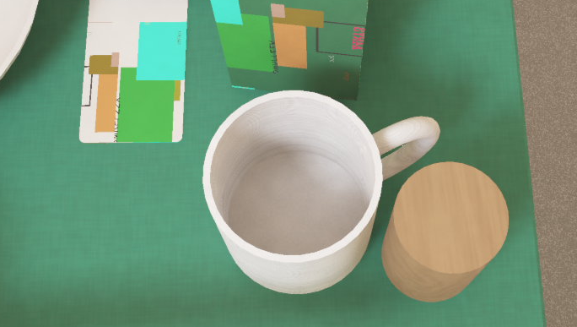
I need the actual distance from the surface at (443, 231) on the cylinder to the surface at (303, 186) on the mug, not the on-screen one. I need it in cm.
10.3 cm
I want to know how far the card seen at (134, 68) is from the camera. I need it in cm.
47.5 cm
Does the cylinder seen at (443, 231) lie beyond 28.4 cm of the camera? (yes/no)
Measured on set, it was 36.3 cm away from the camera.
Yes
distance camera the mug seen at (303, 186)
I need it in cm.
44.6 cm
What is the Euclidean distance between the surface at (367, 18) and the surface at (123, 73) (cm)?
13.4 cm
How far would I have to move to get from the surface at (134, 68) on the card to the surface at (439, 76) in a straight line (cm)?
16.3 cm
